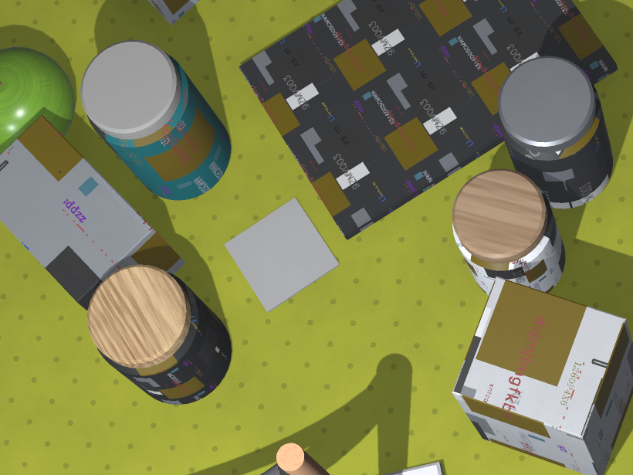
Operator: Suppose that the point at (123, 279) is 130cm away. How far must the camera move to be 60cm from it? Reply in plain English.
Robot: That comes to 70cm.
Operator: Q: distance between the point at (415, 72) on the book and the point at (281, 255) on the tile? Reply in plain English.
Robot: 14.9cm
